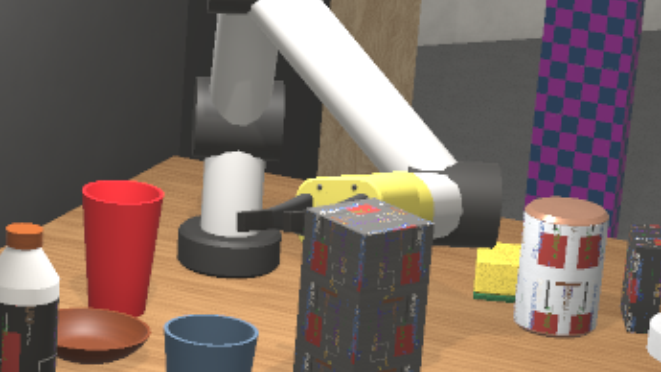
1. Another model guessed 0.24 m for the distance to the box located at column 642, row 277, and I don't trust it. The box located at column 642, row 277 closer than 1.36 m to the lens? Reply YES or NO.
NO.
